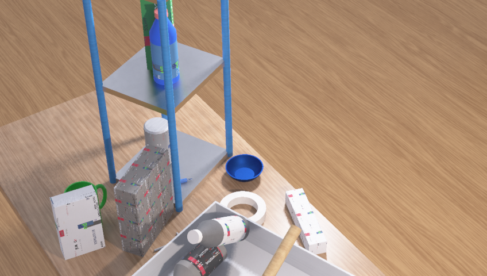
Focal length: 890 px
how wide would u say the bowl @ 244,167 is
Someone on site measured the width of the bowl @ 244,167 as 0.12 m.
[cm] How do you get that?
True size ≈ 12.0 cm (as stated)
So the width is 12.0 cm.
